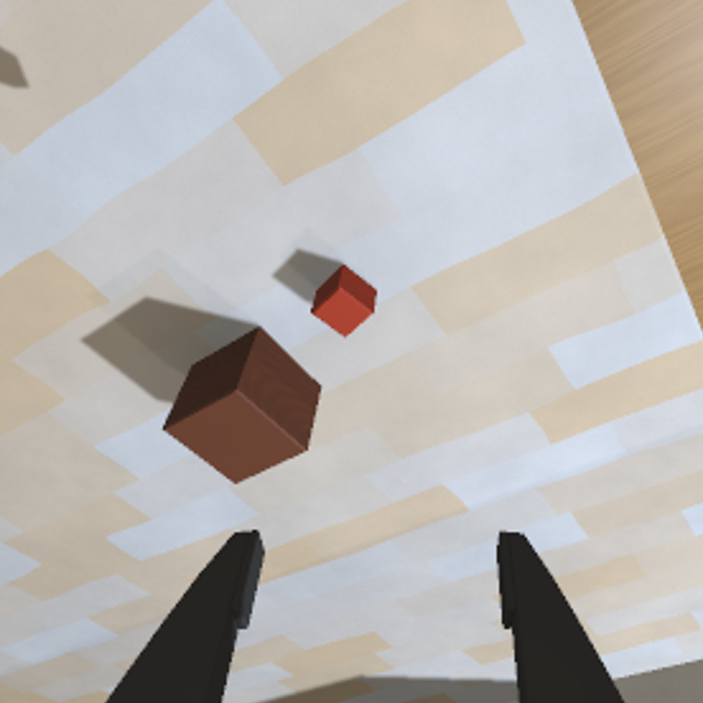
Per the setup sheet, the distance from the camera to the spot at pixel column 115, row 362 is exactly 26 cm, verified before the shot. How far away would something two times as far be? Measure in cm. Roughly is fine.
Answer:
52 cm
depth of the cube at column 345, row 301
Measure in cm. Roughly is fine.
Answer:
Approx. 21 cm
